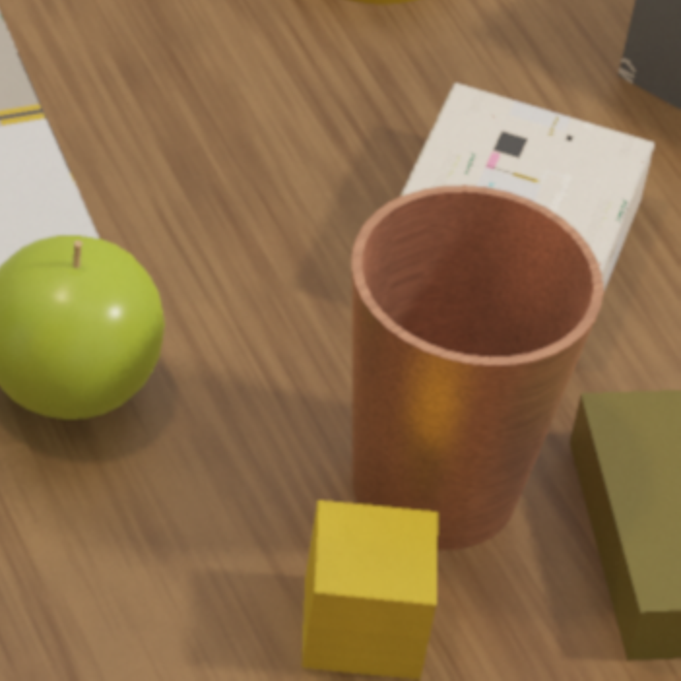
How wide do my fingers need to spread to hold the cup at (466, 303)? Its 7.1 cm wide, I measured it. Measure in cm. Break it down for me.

Physical size ≈ 7.1 cm, as given
No estimate is needed, so the answer is 7.1 cm.
